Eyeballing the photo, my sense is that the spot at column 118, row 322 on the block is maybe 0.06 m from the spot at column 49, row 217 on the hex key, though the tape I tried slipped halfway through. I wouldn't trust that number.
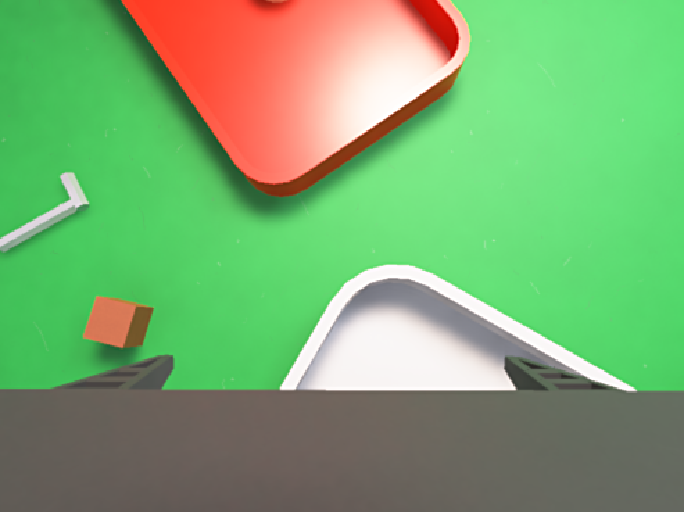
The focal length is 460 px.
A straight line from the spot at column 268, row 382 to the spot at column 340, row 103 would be 0.172 m long.
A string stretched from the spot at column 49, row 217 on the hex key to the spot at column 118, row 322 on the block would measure 0.084 m.
